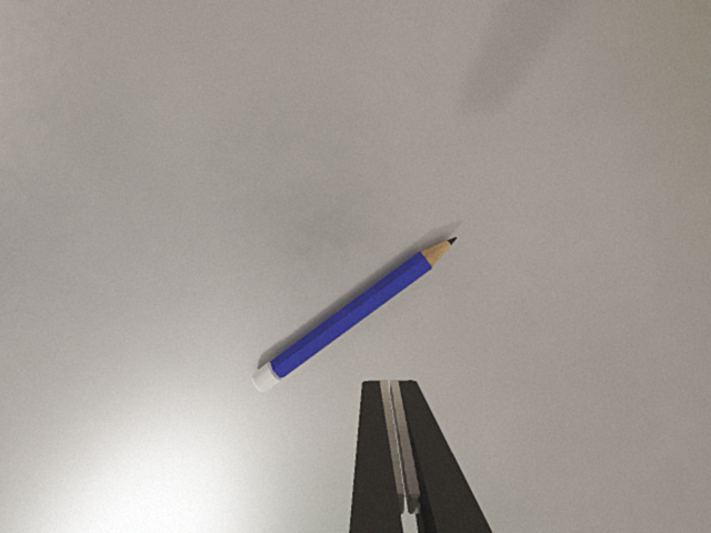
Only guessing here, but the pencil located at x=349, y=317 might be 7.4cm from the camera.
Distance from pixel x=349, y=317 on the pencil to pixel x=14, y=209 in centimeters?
12.2

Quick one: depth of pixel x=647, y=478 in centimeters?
19.6

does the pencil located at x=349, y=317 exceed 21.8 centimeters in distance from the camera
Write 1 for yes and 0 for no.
0

